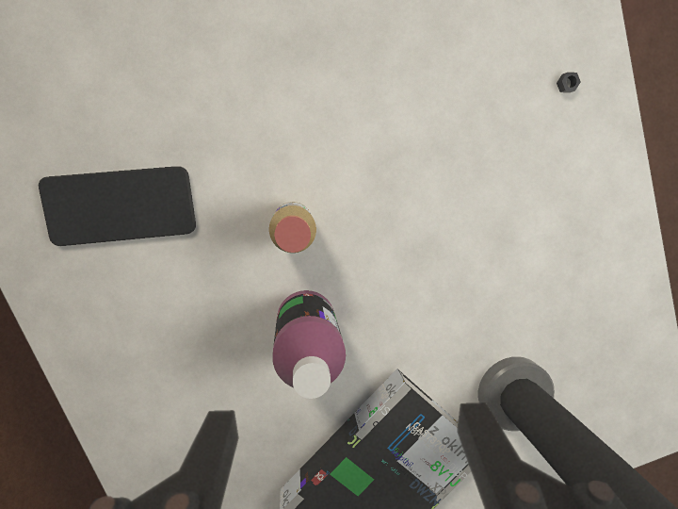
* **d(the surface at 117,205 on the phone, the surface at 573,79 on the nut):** 507mm.
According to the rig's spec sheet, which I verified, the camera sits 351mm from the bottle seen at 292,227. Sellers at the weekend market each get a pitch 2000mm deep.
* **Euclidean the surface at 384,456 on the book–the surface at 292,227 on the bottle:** 302mm.
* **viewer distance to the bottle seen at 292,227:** 351mm.
